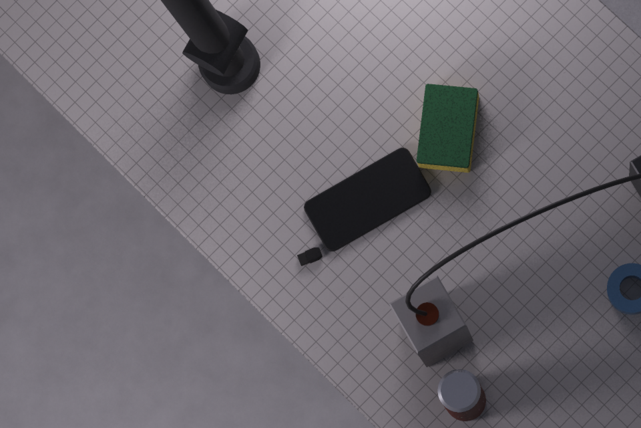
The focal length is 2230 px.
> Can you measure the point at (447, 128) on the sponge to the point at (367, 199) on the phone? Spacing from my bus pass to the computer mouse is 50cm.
~14cm
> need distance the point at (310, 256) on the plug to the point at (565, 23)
~45cm
